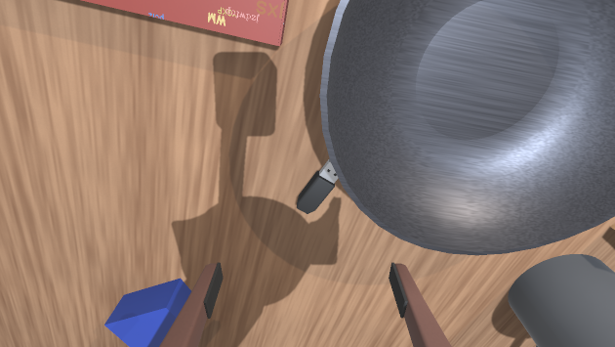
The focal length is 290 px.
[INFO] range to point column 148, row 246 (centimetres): 23.5
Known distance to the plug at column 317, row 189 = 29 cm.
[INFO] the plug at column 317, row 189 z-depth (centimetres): 29
